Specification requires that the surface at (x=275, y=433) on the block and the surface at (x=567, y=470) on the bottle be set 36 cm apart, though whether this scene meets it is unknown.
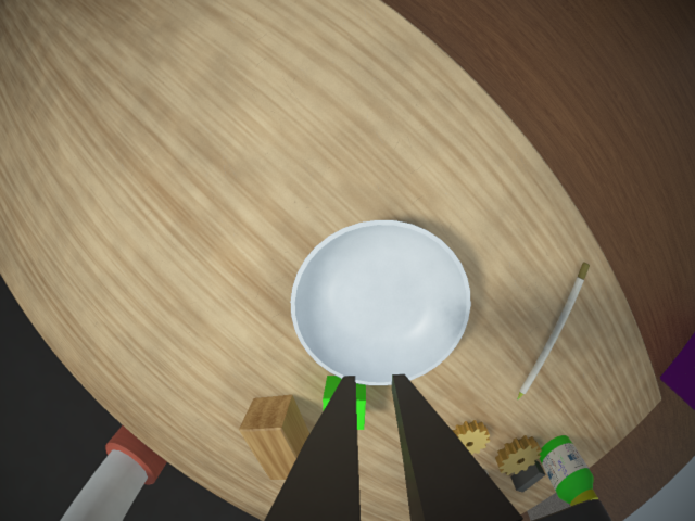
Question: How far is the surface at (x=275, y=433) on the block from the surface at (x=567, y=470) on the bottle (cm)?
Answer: About 31 cm.

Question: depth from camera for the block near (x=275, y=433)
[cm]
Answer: 22.8 cm or so.

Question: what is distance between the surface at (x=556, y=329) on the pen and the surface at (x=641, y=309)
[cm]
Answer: Just about 160.9 cm.

